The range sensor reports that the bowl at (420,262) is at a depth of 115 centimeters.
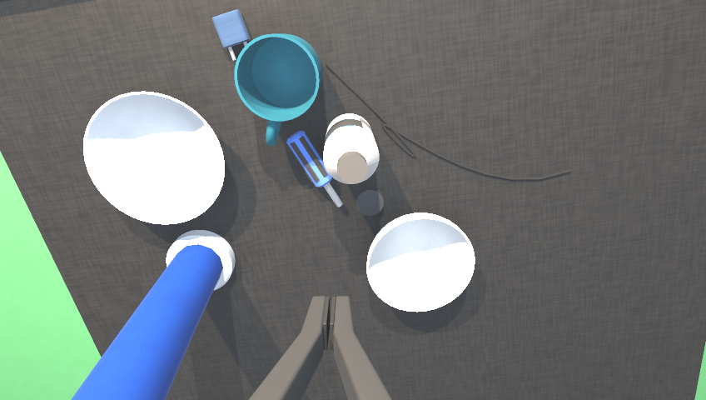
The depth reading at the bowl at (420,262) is 115 centimeters.
